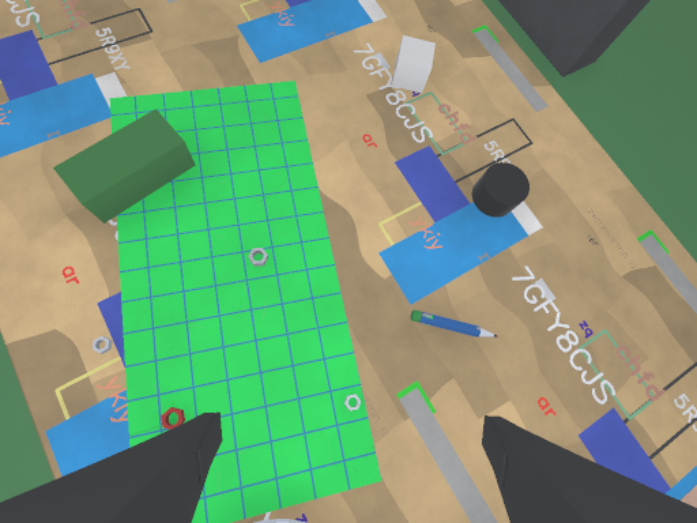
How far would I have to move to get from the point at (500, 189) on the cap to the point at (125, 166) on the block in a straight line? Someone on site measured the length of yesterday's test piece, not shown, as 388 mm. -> Around 362 mm.
